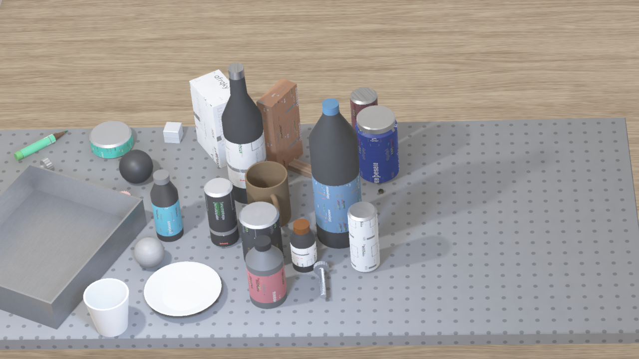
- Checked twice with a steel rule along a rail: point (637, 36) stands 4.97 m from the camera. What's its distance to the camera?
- It's 4.97 m away.
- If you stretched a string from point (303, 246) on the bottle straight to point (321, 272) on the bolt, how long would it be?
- 0.06 m
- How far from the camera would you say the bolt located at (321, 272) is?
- The camera is 3.33 m from the bolt located at (321, 272).
